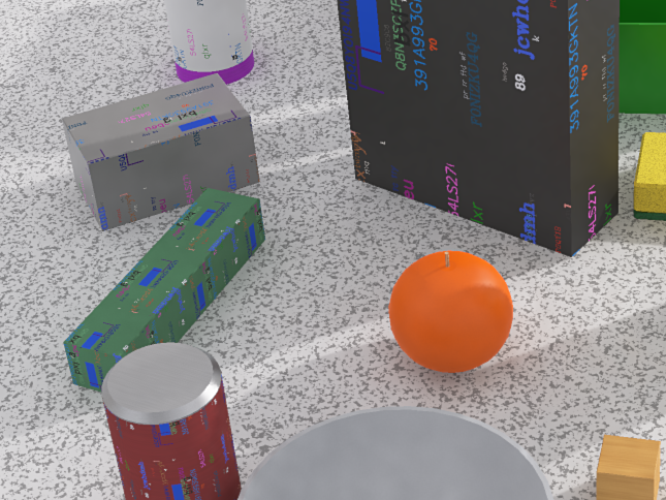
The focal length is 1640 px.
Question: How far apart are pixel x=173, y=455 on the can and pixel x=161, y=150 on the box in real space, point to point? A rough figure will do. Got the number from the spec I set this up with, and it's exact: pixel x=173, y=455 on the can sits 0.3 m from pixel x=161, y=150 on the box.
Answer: Using the given value, 0.3 m.

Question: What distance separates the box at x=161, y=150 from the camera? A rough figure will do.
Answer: It's 0.96 m away.

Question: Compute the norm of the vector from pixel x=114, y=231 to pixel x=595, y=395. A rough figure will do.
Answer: 0.31 m

